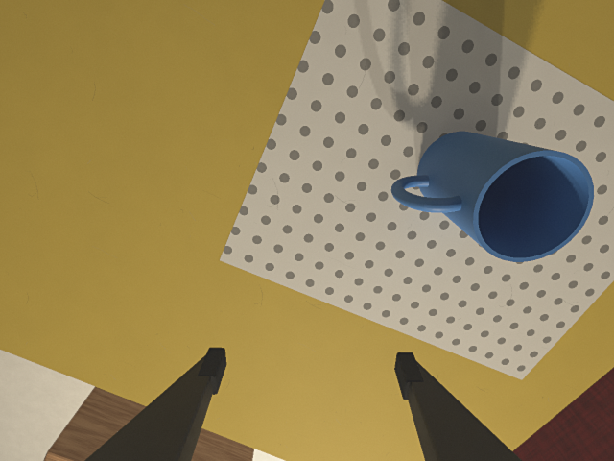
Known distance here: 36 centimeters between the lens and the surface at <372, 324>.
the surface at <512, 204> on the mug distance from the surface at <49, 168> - 39.4 centimeters
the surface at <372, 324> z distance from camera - 36 centimeters
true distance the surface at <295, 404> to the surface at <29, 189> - 36 centimeters
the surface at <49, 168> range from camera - 29.7 centimeters
